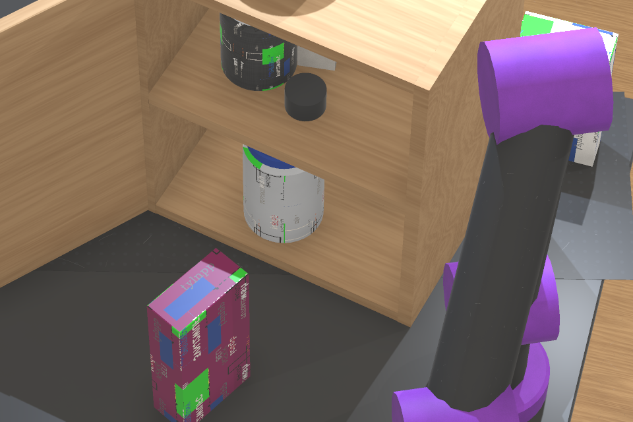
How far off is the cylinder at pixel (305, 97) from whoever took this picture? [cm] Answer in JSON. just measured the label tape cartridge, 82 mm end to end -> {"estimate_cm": 257}
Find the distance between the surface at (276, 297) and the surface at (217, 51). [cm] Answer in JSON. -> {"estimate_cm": 26}
